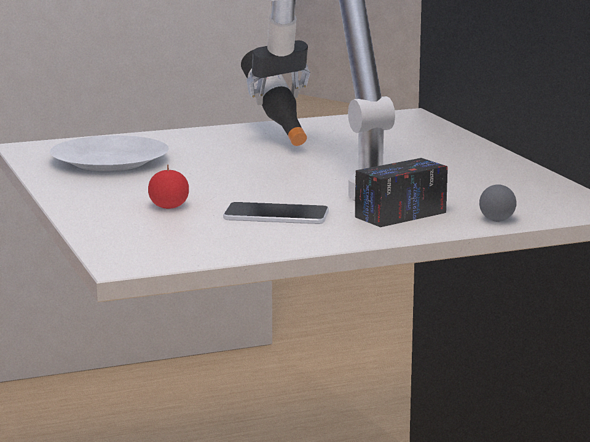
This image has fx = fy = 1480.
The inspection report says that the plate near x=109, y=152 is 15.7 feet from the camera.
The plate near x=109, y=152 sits 15.7 feet from the camera.
